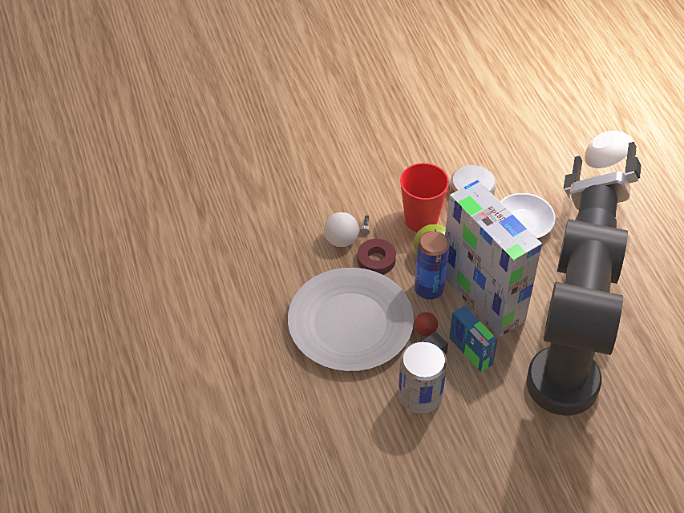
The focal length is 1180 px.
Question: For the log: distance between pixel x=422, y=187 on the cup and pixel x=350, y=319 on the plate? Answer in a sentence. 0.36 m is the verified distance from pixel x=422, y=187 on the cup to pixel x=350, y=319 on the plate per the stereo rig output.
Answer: It's 0.36 m.

